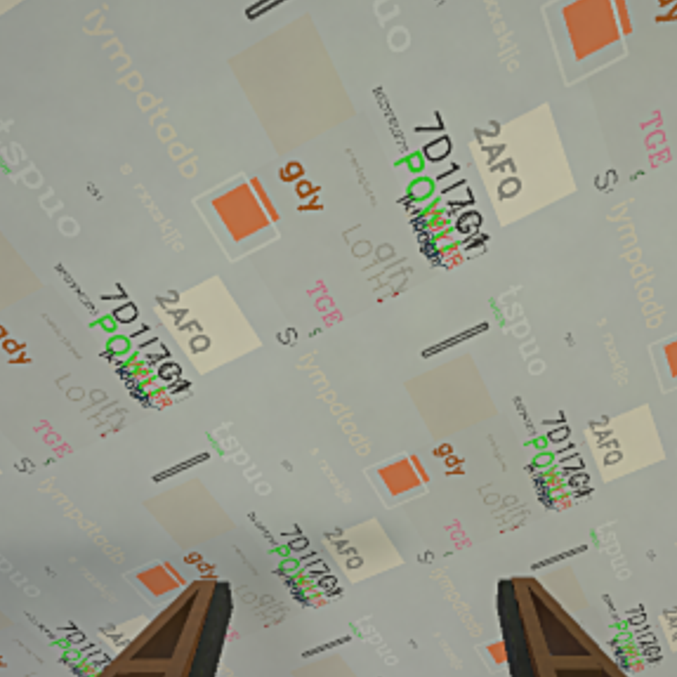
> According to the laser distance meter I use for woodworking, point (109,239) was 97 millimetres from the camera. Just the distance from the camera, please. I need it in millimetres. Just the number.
97
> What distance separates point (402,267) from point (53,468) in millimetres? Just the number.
65
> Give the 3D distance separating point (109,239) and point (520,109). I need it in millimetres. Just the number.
57
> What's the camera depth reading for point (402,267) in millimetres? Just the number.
98
